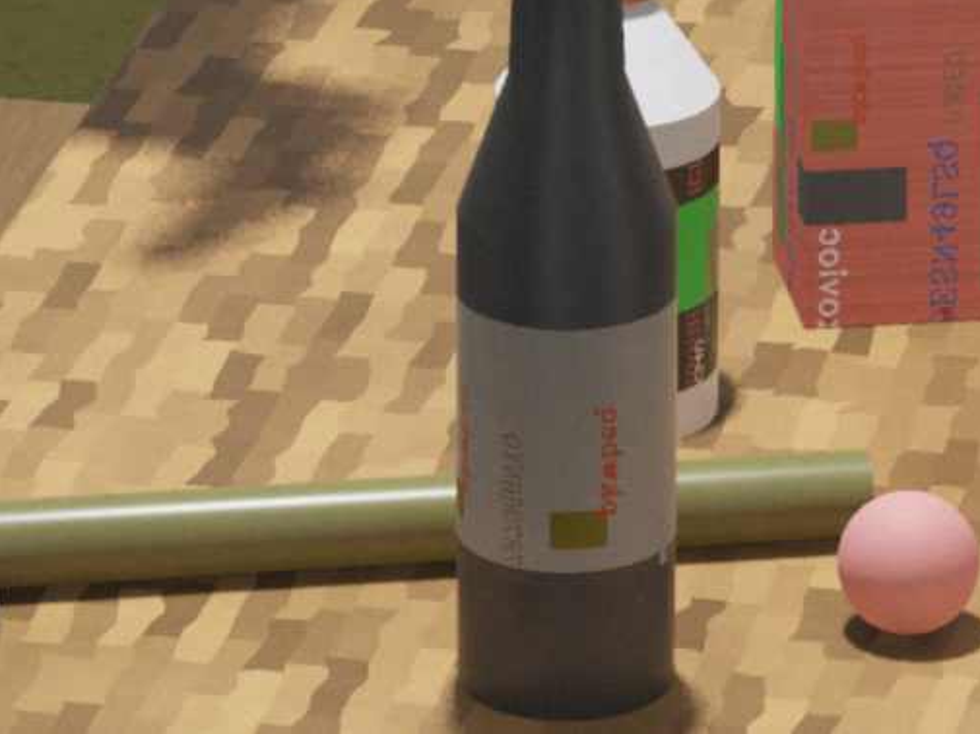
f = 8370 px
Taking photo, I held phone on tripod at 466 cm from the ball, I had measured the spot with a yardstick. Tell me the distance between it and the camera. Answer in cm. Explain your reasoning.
Depth = 466.0 cm (from the question)
There's nothing to calculate: the depth is 466.0 cm.
